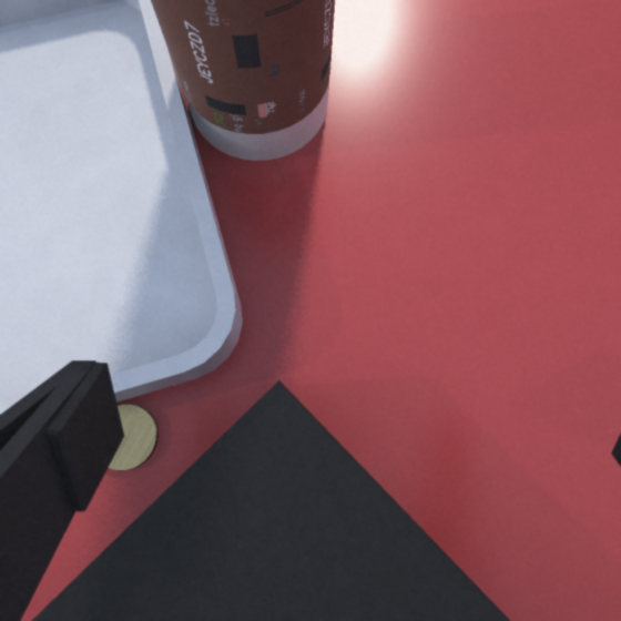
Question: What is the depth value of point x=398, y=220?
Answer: Point x=398, y=220 sits about 15.9 cm away.

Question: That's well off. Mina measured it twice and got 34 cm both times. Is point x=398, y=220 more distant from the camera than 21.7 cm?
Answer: yes

